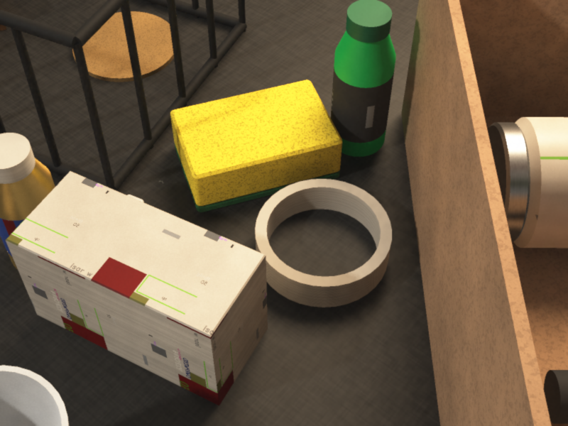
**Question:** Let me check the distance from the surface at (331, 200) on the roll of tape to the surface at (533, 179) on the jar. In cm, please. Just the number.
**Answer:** 14.3

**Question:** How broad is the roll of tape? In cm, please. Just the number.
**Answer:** 8.9

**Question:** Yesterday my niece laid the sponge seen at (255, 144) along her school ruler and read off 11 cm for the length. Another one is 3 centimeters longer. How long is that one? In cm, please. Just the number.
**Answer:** 14

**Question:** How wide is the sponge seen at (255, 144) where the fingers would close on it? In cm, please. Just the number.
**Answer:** 7.6

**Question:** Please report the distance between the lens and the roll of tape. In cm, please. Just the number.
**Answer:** 56.7

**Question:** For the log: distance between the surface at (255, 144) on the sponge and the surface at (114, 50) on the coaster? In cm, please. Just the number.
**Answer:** 18.7

